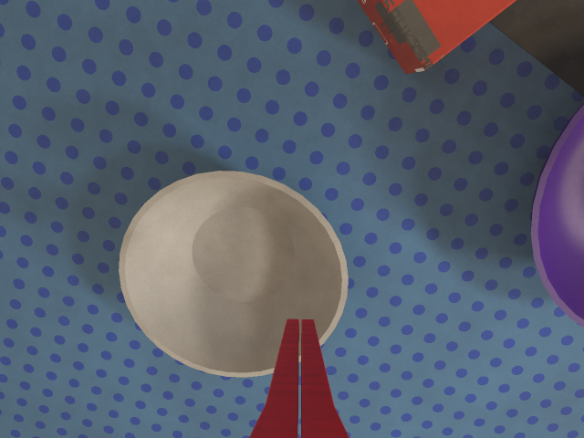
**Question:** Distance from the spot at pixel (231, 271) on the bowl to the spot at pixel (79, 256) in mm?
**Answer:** 91

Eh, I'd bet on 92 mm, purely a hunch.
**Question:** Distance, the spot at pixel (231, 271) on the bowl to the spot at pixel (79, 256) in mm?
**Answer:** 91

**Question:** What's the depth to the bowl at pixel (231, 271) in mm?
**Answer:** 221

